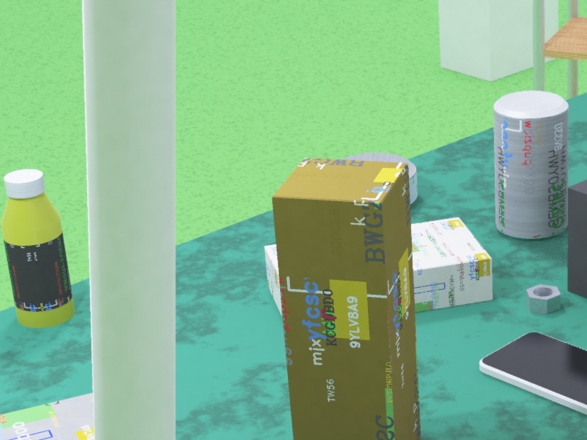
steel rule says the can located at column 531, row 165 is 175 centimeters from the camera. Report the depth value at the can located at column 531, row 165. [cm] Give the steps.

Distance = 175.0 cm (your figure)
So the depth is 175.0 cm.
